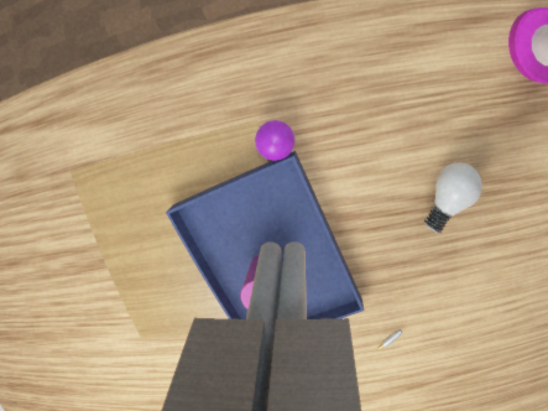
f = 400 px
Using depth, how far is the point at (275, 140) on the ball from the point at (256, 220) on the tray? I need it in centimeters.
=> 11.6 cm
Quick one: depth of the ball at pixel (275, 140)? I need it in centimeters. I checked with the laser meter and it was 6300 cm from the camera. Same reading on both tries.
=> About 40.4 cm, going by the photo. Is 6300 cm a typo?
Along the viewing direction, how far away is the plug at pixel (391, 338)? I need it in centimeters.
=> 51.4 cm
